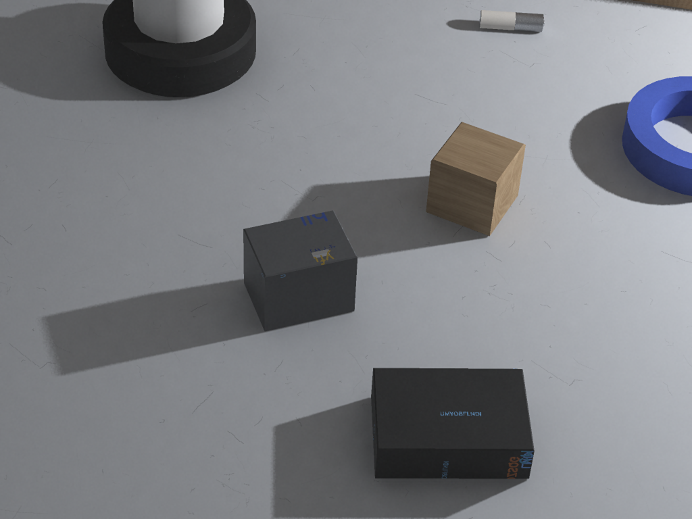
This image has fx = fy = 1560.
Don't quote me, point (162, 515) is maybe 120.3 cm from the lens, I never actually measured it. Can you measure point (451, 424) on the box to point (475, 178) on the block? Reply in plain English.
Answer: That's roughly 20.1 cm.
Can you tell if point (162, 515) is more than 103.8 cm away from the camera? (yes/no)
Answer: no
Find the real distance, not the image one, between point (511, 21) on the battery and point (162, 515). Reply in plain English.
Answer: About 53.6 cm.
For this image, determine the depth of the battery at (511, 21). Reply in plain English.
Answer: 123.7 cm, roughly.
